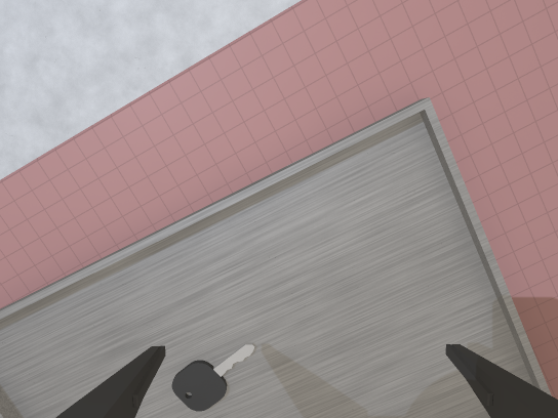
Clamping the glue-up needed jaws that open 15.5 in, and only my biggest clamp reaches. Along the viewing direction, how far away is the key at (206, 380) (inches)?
9 in.
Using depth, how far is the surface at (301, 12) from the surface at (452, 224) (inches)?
5 in.
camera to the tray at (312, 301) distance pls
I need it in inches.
8.8 in.
